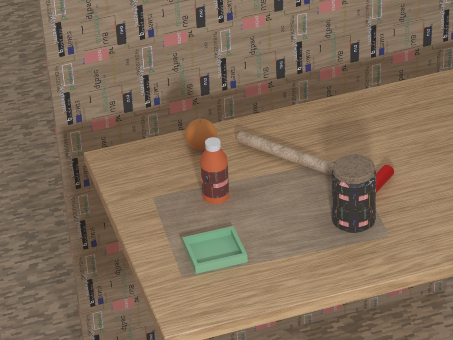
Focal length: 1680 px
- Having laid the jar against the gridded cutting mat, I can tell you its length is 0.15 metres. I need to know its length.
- 0.15 metres
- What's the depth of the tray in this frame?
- 3.2 metres
